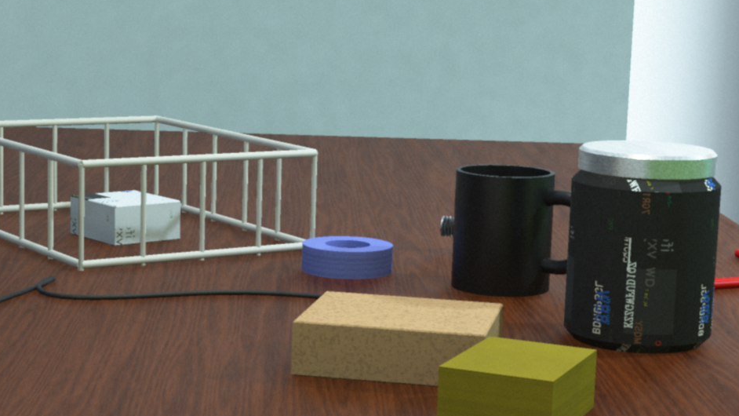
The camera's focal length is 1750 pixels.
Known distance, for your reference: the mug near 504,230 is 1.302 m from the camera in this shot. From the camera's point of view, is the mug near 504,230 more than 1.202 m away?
Yes.

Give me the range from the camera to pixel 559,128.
7.11 m.

